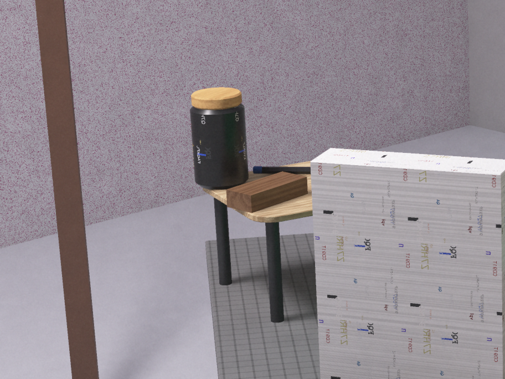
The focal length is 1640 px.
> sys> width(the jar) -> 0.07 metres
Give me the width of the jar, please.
0.07 metres
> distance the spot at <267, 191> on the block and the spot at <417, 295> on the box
~0.43 metres
